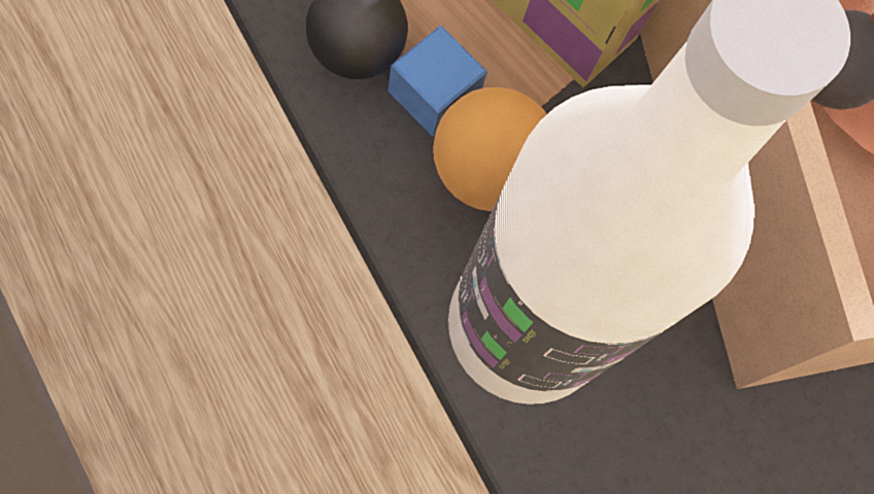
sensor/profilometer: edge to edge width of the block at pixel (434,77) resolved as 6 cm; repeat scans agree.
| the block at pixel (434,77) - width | 6 cm. |
